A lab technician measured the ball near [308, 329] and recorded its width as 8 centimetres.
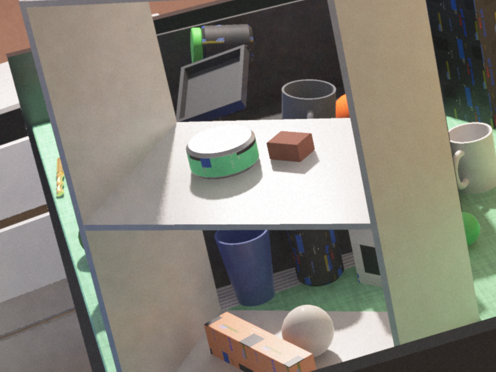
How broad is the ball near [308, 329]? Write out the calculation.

Actual size = 8.0 cm (given)
Answer: 8.0 cm
